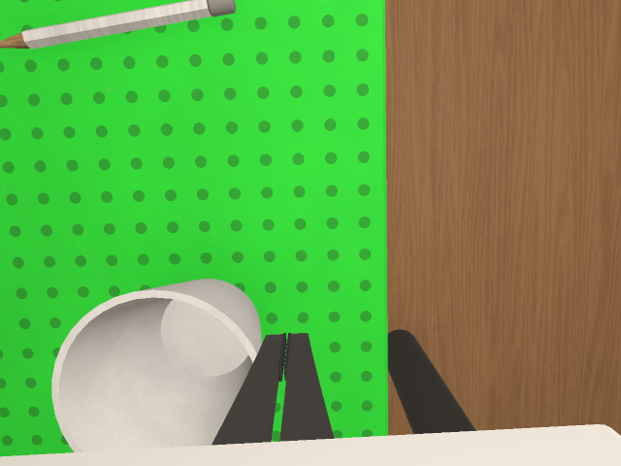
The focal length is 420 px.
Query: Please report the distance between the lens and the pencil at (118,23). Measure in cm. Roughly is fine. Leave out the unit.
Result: 22
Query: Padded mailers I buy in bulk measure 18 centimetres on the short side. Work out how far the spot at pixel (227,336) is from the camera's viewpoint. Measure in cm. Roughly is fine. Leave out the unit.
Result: 24
